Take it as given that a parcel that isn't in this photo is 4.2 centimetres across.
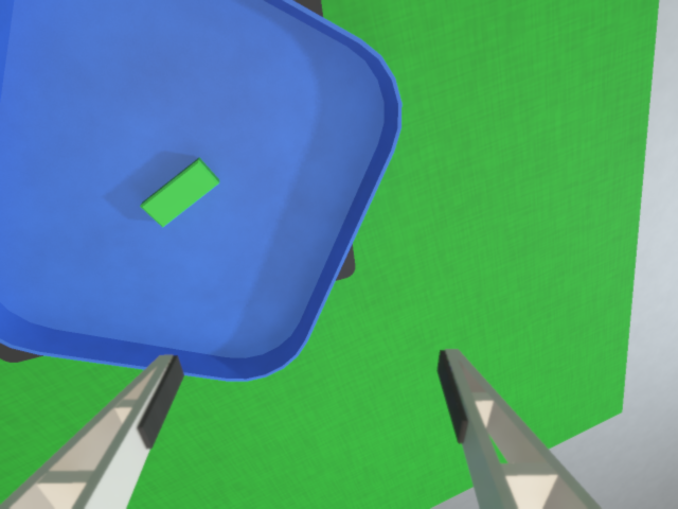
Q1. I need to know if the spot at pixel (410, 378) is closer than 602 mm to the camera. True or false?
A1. true

